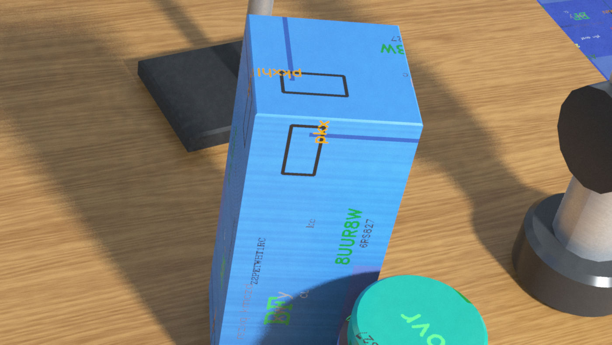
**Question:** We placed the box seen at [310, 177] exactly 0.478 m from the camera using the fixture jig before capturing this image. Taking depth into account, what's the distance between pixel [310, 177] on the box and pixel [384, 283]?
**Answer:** 0.065 m

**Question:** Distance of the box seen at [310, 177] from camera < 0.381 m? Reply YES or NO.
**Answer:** NO

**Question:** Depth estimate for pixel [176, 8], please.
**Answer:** 0.823 m

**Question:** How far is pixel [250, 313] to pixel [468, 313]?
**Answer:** 0.107 m

